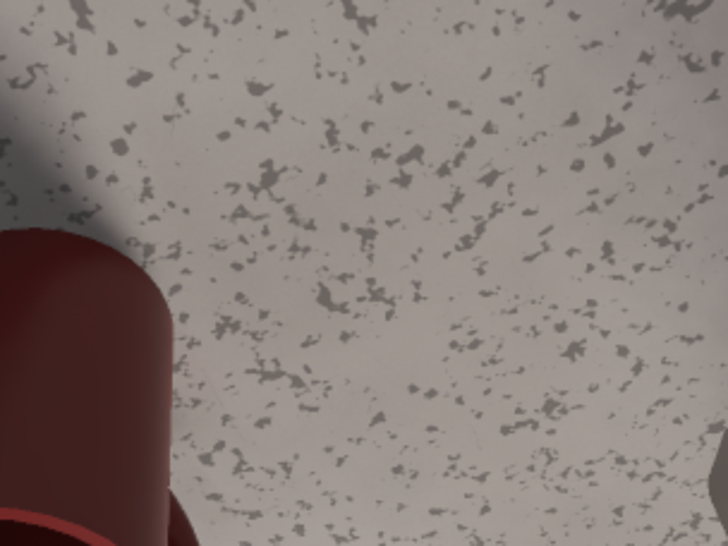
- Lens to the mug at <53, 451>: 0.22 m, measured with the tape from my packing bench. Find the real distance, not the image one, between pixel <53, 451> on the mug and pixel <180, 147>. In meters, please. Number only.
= 0.08
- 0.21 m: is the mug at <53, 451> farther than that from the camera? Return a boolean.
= true
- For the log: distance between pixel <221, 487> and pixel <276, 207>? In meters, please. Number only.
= 0.11
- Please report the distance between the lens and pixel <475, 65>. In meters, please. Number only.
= 0.26
